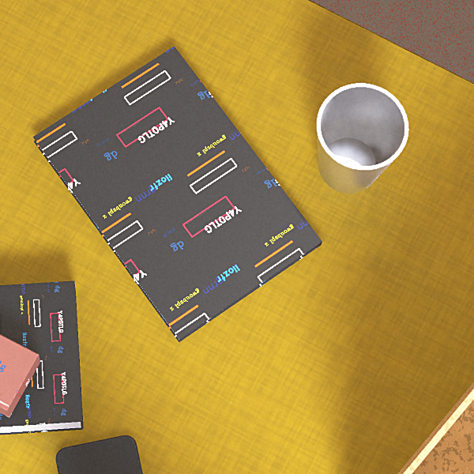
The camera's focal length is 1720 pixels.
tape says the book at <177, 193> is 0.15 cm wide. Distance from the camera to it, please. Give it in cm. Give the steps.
0.15 cm can't be right, so I'll go by the picture.
True size ~ 15.2 cm
Edges: (107, 241), (245, 141)
Size in pixels = sqrt((245 - 107)**2 + (241 - 141)**2) = 170 px
Distance from the camera = focal length * true size / size in pixels = 1720 * 15.2 / 170 = 153.8 cm
